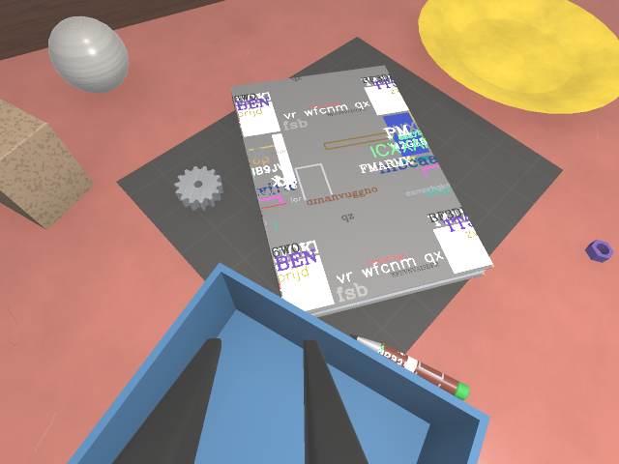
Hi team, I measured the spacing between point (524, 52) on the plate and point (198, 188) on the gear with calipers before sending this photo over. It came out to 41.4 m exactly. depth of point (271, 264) 29.8 cm
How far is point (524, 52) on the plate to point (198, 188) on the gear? Roughly 41.4 cm. The 41.4 m figure must have the wrong number or unit.
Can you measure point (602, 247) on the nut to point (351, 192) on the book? 22 cm
